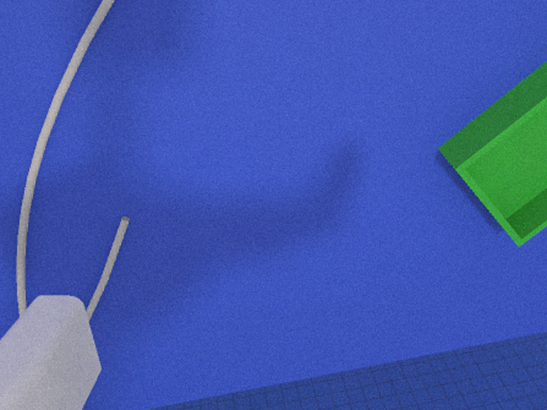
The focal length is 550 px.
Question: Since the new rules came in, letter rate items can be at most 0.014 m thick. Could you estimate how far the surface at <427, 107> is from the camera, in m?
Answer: About 0.265 m

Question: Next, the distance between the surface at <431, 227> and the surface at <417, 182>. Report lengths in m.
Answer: About 0.033 m

